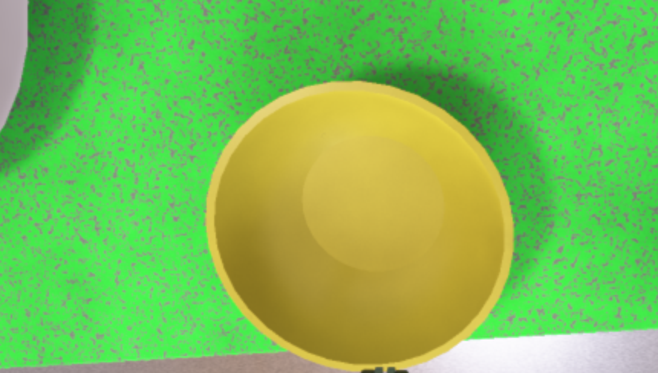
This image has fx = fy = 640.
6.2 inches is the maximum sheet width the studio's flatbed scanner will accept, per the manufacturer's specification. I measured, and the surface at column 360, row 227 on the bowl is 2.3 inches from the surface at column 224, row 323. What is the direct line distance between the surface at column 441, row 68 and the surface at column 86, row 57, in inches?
4.1 inches
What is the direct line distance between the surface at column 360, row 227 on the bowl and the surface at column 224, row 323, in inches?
2.3 inches
